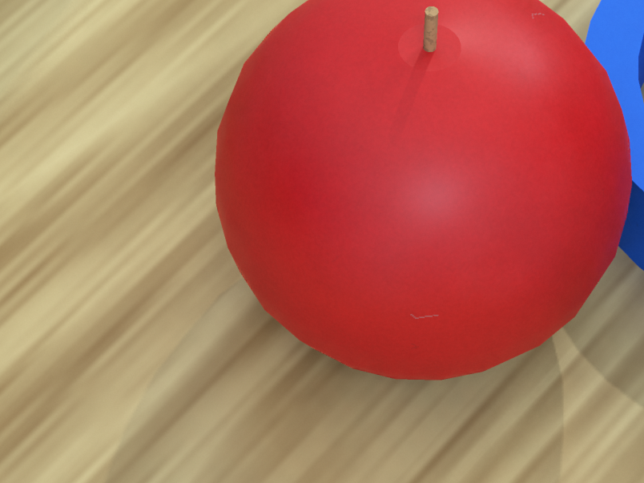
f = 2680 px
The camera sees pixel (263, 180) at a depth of 20.1 in.
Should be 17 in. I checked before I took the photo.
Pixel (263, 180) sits 17 in from the camera.
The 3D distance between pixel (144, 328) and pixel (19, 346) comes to 0.9 in.
